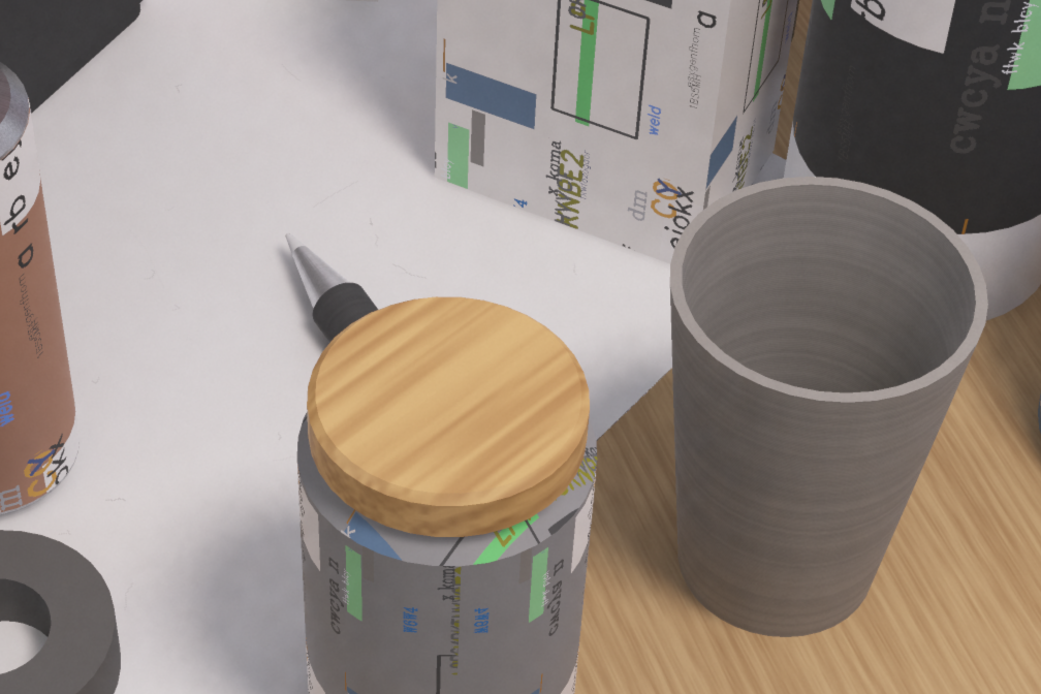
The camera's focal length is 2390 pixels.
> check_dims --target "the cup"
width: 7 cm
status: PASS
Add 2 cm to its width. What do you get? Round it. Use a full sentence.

Going by the figure you gave, it's 9 cm.

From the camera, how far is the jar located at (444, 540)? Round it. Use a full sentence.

The range from the camera to the jar located at (444, 540) is 53 cm.

